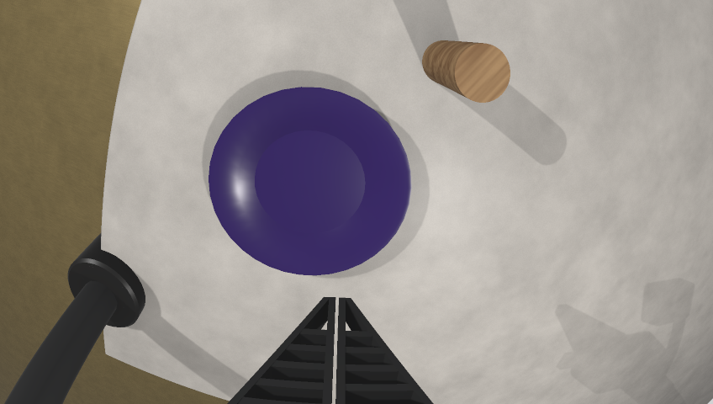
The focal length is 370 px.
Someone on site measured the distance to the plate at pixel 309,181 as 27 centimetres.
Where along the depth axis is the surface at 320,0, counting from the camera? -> approx. 22 centimetres
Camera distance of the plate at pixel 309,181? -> 27 centimetres
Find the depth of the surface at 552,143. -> approx. 27 centimetres
